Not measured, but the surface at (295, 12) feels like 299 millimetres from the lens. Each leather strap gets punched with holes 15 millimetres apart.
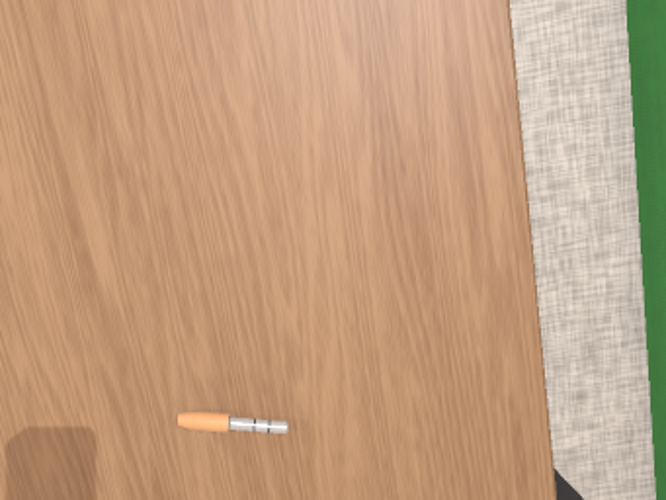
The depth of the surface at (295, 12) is 334 millimetres.
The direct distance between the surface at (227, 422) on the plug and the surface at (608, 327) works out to 789 millimetres.
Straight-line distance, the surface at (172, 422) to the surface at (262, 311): 74 millimetres.
